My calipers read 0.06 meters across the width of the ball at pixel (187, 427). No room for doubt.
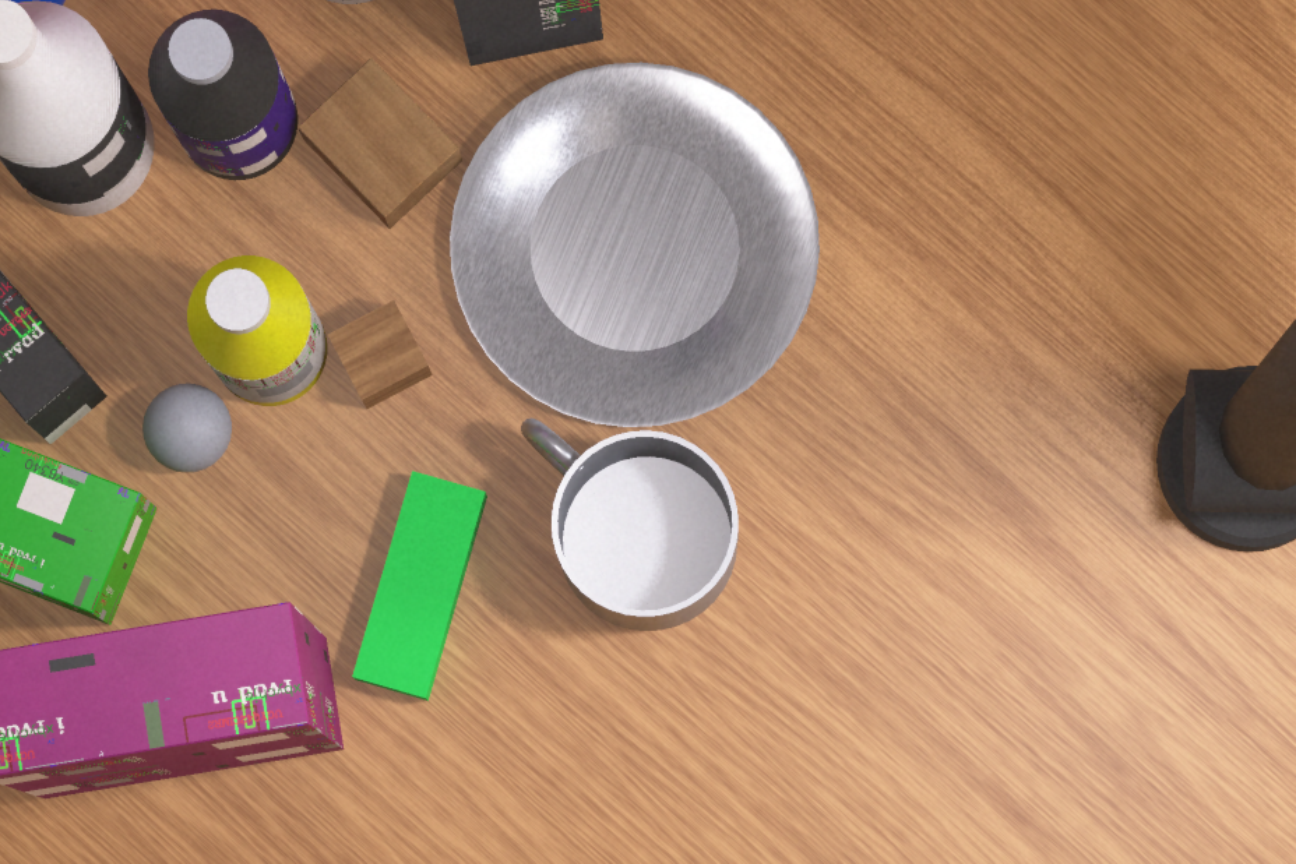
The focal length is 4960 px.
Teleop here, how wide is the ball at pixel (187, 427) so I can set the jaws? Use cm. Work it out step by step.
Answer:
Physical span = 6.0 cm (as stated)
No estimate is needed, so the answer is 6.0 cm.
